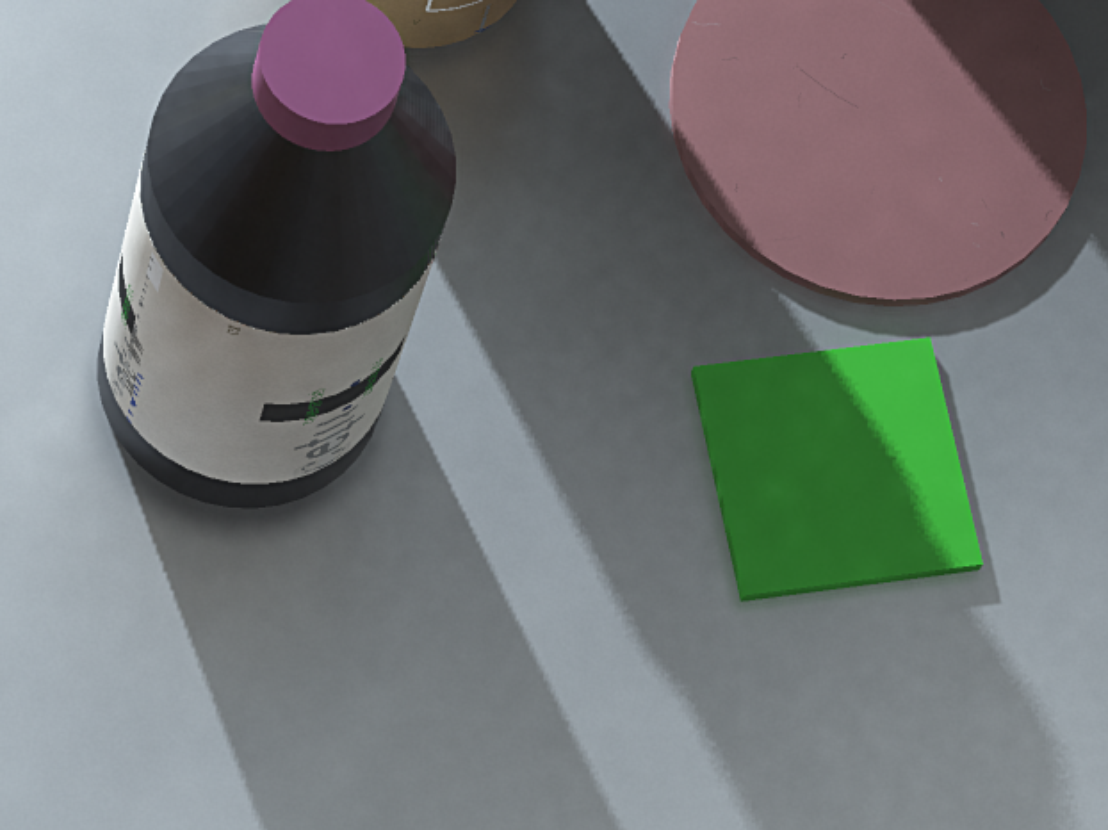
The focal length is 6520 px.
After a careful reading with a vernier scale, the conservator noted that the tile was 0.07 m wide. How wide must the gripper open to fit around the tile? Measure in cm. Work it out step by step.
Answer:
Actual span = 7.0 cm, as given
Answer: 7.0 cm
